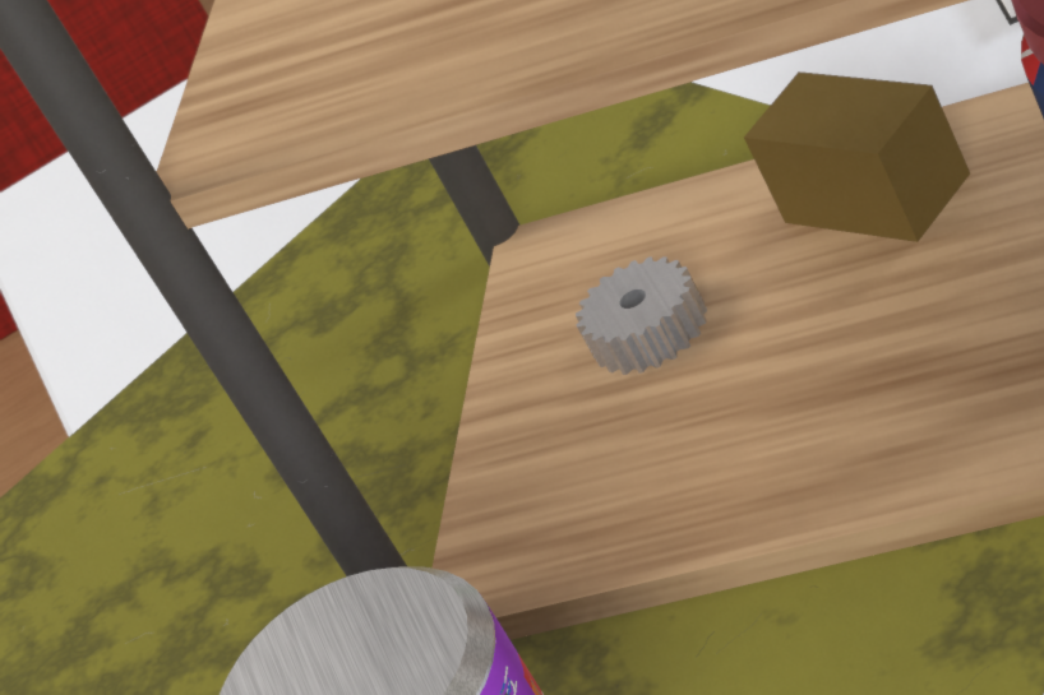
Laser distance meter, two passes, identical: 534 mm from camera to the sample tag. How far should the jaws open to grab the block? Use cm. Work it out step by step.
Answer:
Distance from the camera: about 85.1 cm
Edges: (849, 231), (864, 79)
Apparent size = sqrt((864 - 849)^2 + (231 - 79)^2) = 153 px
Focal length: about 2980 px
Actual size = distance from the camera * apparent size / focal length = 85.1 * 153 / 2980 = 4.4 cm
